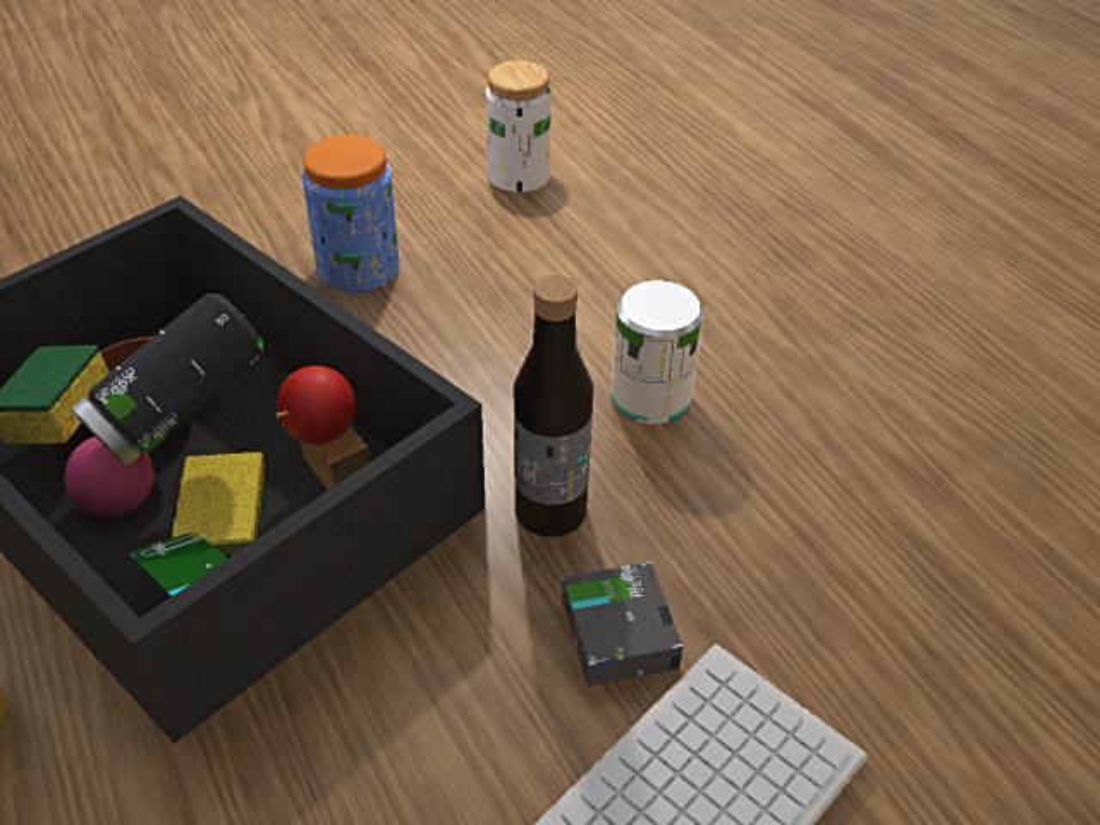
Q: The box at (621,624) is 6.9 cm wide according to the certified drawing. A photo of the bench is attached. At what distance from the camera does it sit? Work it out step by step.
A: Actual span = 6.9 cm (as stated)
Endpoints: (573, 632), (670, 613)
Span in the image = √((670 - 573)² + (632 - 613)²) = 99 px
Focal length ≈ 1150 px
Depth = focal length × actual span / span in the image = 1150 × 6.9 / 99 = 80.2 cm
